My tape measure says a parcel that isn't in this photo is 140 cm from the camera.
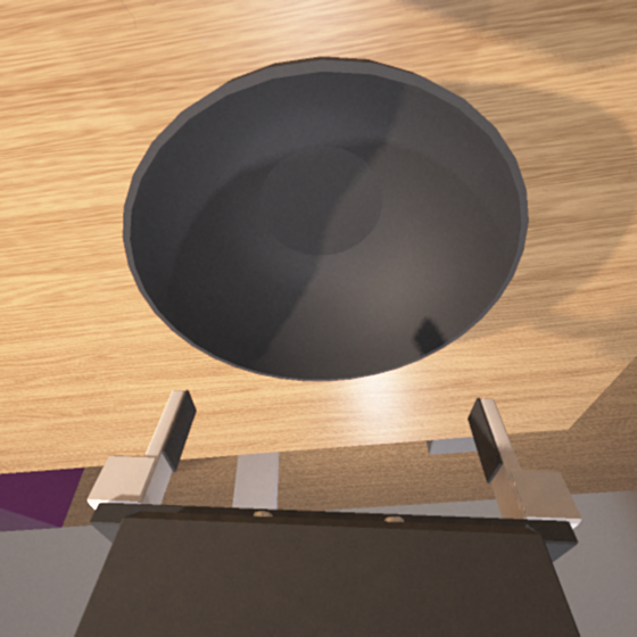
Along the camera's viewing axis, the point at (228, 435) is 48.5 cm out.
